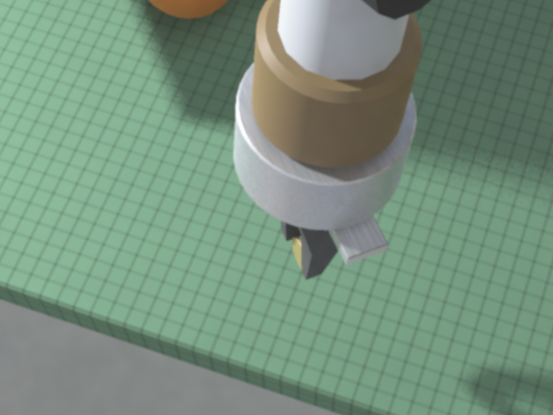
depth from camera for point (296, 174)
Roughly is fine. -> Somewhere near 42 centimeters.
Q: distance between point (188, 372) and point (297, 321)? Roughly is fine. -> roughly 87 centimeters
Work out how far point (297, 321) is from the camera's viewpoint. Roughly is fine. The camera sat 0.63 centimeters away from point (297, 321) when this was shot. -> About 62 centimeters, going by the photo. Is 0.63 centimeters a typo?
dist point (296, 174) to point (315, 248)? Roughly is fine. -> About 8 centimeters apart.
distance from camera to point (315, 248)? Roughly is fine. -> Somewhere near 49 centimeters.
